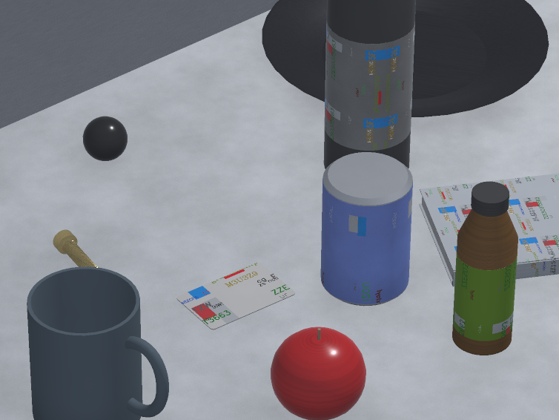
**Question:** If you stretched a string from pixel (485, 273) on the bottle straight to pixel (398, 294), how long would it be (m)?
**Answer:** The distance from pixel (485, 273) on the bottle to pixel (398, 294) is 0.13 m.

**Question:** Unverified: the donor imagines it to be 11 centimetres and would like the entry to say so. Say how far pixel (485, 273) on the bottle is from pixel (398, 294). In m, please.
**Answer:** Between pixel (485, 273) on the bottle and pixel (398, 294), the distance is 0.13 m.

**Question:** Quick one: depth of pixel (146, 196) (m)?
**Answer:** The depth of pixel (146, 196) is 2.66 m.

